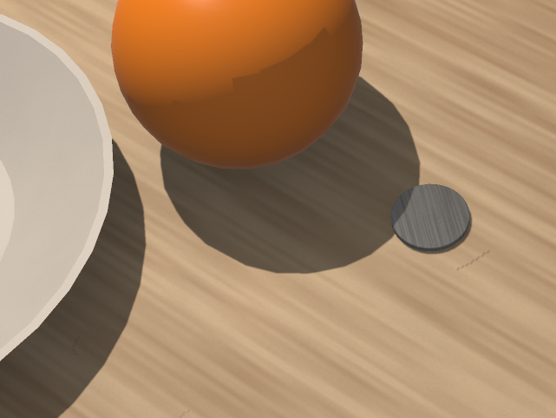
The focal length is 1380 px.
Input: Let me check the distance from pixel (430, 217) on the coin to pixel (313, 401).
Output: 2.9 inches
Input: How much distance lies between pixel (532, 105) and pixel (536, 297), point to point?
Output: 3 inches
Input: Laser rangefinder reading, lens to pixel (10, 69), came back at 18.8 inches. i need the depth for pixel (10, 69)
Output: 18.8 inches
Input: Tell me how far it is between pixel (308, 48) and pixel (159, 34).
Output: 1.8 inches
